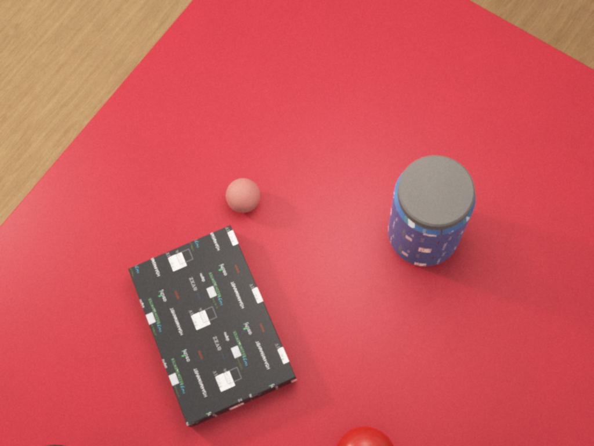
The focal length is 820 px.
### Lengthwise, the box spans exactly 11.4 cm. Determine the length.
11.4 cm.

